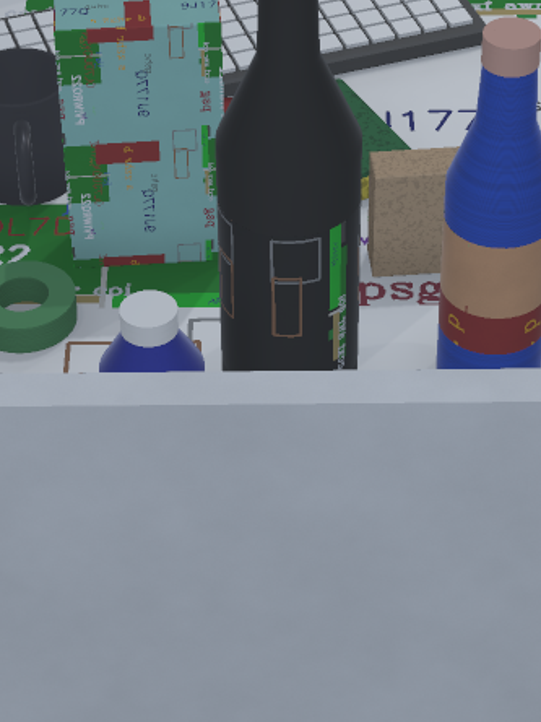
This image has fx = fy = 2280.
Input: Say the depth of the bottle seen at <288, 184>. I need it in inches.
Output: 45.2 inches
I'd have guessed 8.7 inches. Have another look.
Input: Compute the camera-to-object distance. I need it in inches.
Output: 45.2 inches
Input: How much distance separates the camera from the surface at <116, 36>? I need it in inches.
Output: 50.6 inches
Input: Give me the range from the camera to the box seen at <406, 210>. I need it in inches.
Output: 53.2 inches
